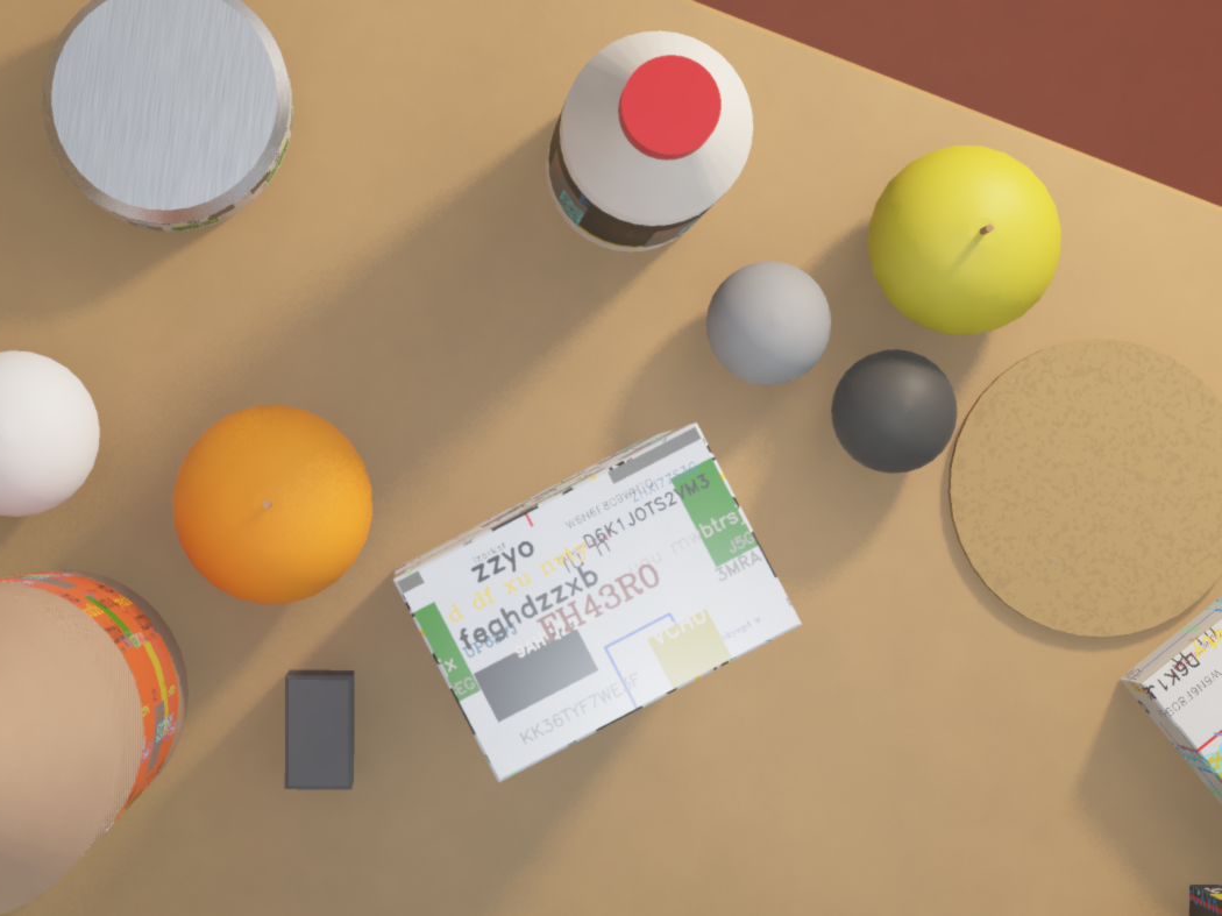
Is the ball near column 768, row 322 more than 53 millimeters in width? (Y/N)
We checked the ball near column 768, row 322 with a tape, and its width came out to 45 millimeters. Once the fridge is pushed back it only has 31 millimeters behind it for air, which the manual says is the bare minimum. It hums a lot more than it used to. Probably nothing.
N
